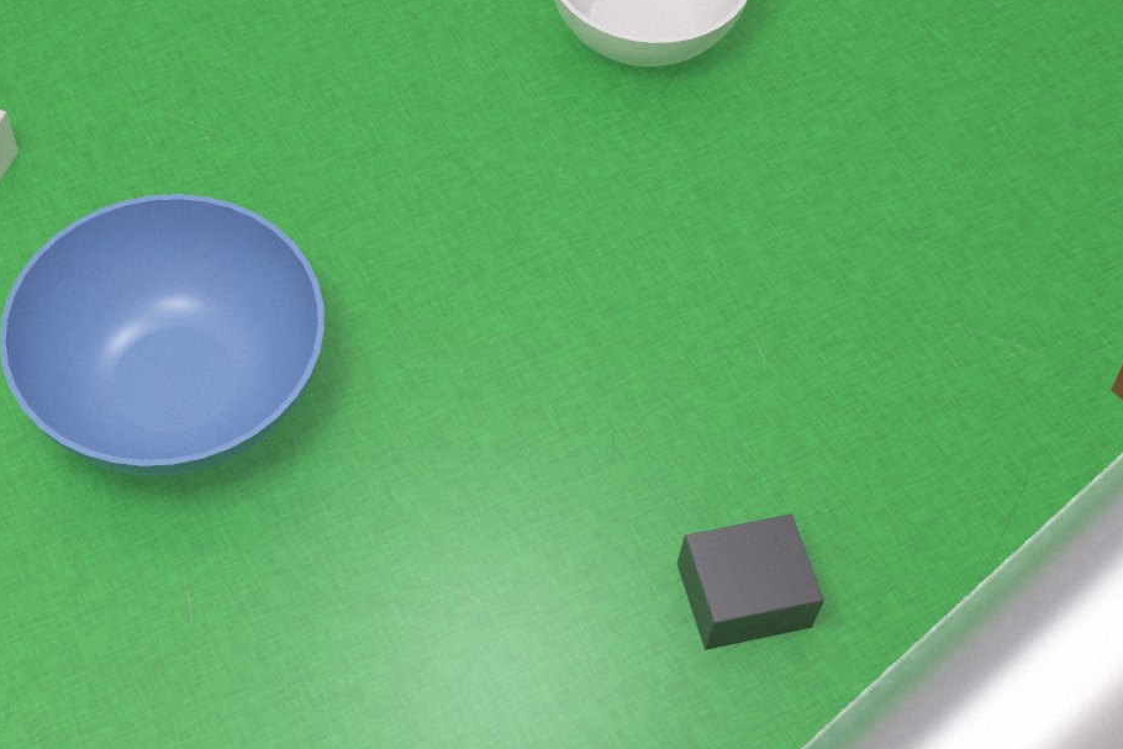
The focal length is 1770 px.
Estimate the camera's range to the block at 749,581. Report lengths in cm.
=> 77.5 cm.
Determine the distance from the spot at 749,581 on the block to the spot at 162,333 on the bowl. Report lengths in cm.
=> 31.1 cm.
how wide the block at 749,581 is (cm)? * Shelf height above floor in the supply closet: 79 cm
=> 5.6 cm.
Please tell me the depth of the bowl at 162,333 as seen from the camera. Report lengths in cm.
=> 87.6 cm.
